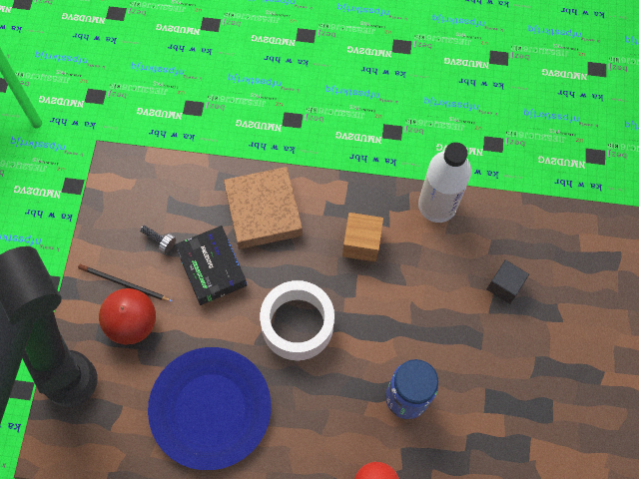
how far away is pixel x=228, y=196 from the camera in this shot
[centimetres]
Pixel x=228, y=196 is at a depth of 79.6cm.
79.6 cm

